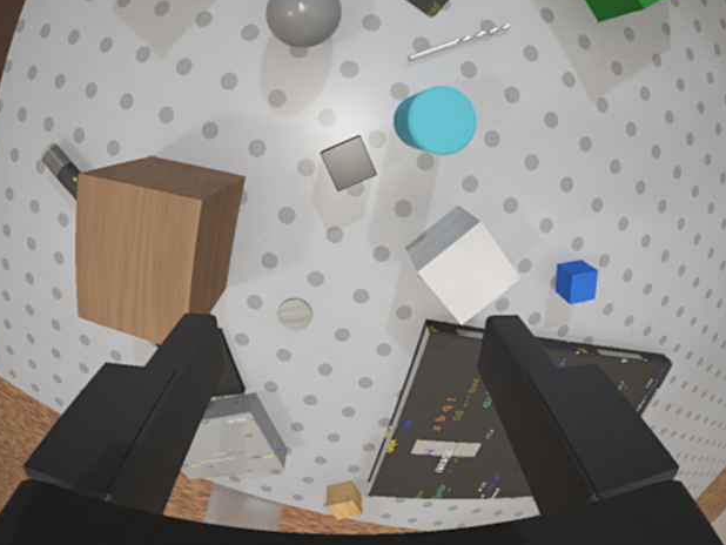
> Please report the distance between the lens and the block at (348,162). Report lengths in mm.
181
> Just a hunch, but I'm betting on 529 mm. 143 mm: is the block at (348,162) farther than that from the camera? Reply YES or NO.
YES
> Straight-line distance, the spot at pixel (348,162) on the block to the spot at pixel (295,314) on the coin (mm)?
98
